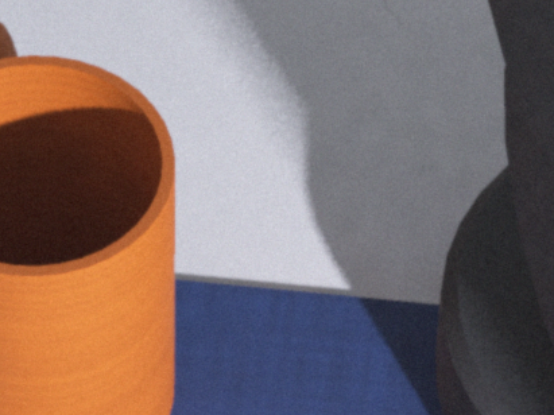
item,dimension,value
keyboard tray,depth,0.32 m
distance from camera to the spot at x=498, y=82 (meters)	1.192
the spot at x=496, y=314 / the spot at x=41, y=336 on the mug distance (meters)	0.119
